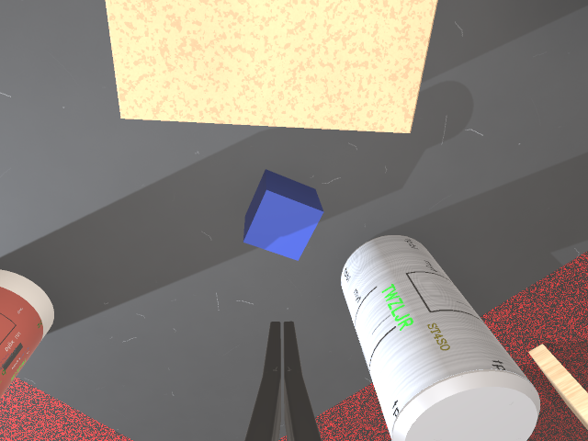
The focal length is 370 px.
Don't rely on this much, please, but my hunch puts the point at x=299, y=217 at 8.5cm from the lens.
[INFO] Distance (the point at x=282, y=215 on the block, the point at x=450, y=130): 11.6cm
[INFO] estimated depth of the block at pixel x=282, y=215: 20.4cm
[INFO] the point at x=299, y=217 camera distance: 20.6cm
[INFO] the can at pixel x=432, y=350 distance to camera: 16.3cm
